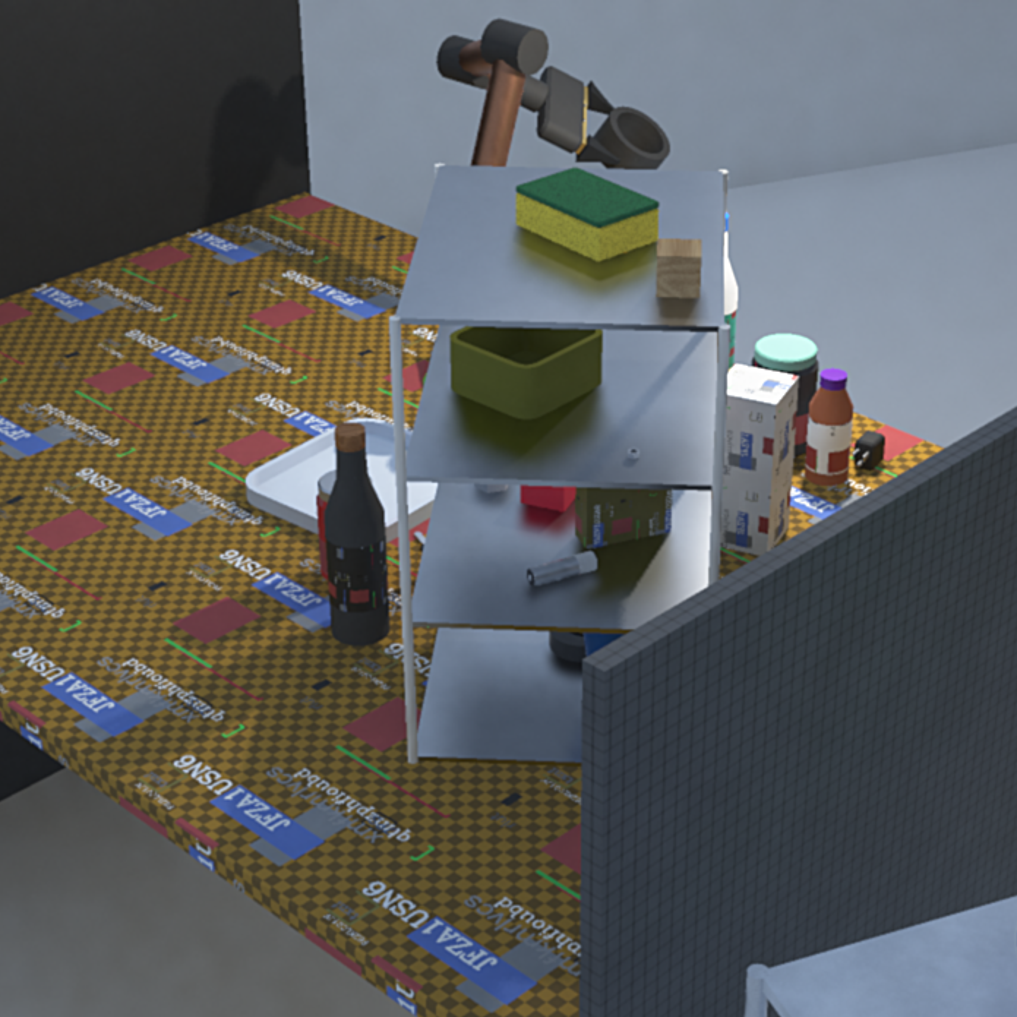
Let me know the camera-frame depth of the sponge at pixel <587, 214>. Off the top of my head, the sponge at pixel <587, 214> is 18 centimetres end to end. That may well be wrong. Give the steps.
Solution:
True size ≈ 13.2 cm
Opposite edges: (518, 185), (653, 242)
Size in the image = sqrt((653 - 518)^2 + (242 - 185)^2) = 147 px
Focal length ≈ 2170 px
Depth = focal length * true size / size in the image = 2170 * 13.2 / 147 = 194.9 cm
